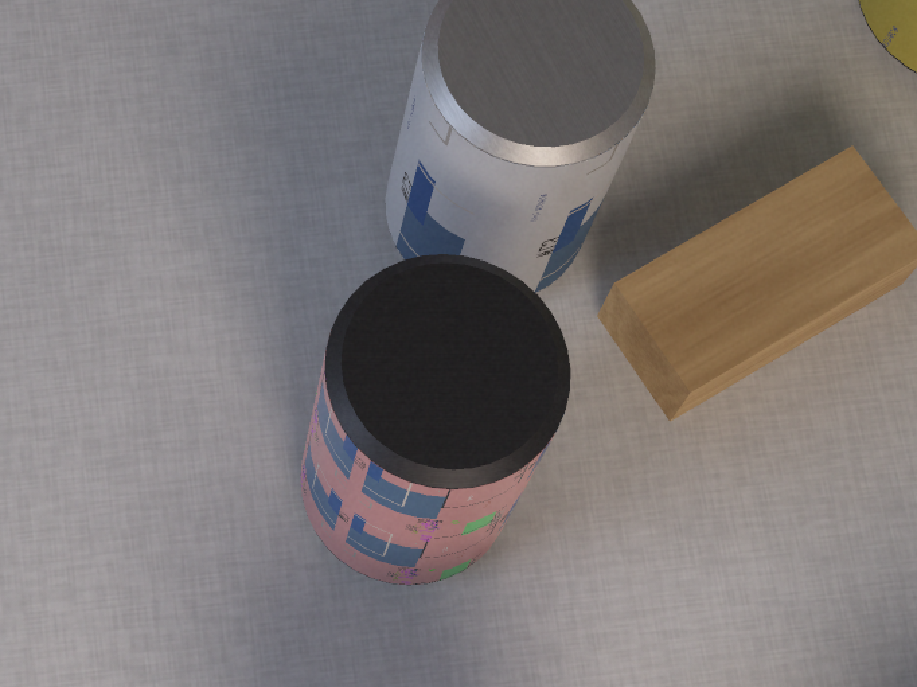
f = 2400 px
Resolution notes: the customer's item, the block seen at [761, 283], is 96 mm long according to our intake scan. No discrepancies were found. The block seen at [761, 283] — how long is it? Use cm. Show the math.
Actual size ≈ 9.6 cm (given)
Answer: 9.6 cm
